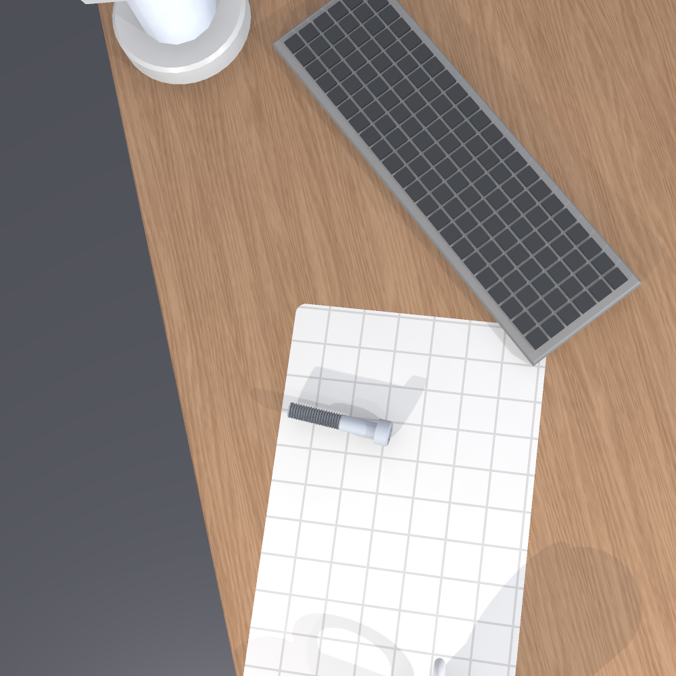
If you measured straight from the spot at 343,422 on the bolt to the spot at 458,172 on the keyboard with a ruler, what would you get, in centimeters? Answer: ~27.4 centimeters
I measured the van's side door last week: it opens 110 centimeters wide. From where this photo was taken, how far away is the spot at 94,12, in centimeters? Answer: Looks like 198.8 centimeters.
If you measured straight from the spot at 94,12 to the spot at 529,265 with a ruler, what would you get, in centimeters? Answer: My estimate is 123.6 centimeters.
